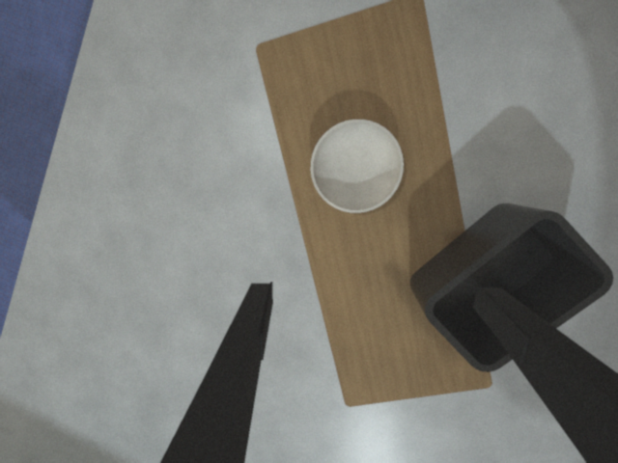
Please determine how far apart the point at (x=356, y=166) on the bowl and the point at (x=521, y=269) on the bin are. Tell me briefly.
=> Around 239 mm.
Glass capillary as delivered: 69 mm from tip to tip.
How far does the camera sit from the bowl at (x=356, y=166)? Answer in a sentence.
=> Its depth is about 401 mm.
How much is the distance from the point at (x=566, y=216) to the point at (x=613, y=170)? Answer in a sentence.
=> It's about 69 mm.
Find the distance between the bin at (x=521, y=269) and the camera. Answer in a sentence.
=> The depth is 400 mm.
